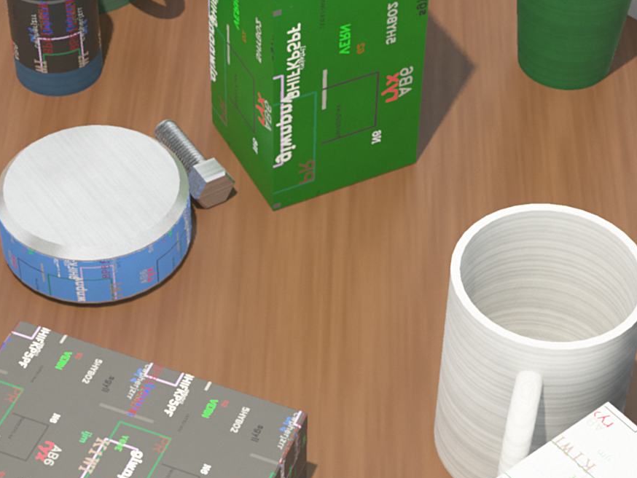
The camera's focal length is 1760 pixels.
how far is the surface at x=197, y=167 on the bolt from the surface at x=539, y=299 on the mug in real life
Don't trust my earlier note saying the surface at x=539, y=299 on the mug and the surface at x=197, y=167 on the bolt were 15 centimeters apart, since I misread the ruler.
18 centimeters.
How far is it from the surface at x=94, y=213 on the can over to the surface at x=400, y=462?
17 centimeters.
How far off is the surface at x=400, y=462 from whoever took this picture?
71 centimeters.
